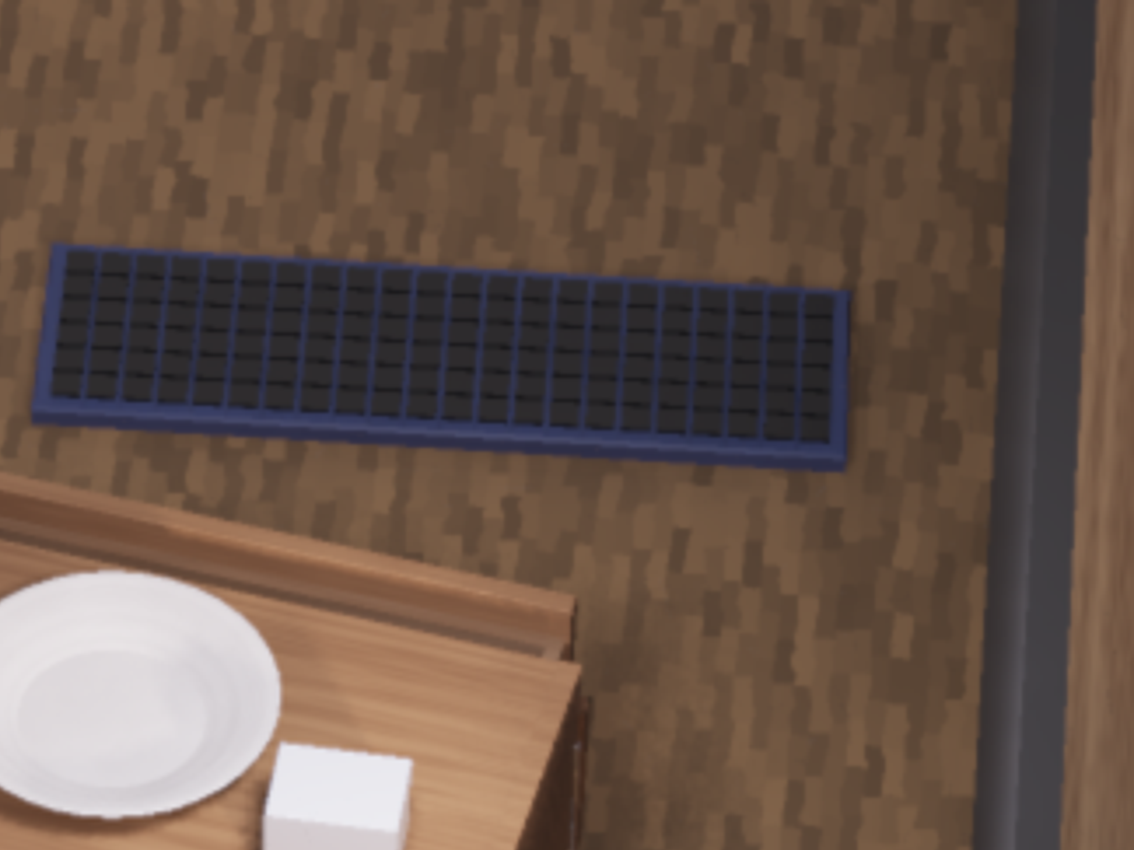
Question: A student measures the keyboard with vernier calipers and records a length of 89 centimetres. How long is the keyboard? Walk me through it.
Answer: Real span = 89.0 cm (your figure)
Answer: 89.0 cm
